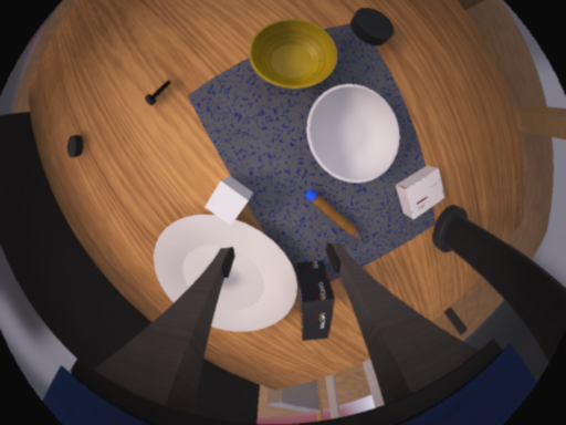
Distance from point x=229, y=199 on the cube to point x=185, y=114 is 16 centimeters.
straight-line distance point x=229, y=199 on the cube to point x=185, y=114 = 16 centimeters
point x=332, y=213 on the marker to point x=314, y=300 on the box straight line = 13.1 centimeters
